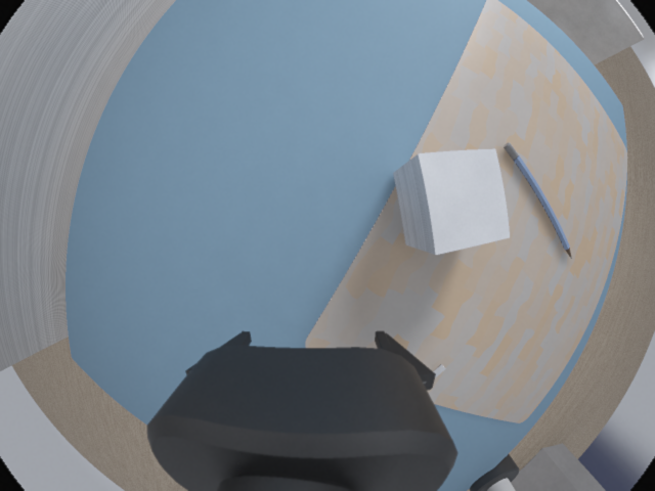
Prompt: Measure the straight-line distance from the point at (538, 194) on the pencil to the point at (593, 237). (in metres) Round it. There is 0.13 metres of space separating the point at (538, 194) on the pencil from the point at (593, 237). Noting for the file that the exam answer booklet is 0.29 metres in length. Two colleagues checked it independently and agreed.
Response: 0.13 metres.

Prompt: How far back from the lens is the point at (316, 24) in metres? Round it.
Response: 0.15 metres.

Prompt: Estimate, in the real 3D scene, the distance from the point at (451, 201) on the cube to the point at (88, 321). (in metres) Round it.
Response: 0.38 metres.

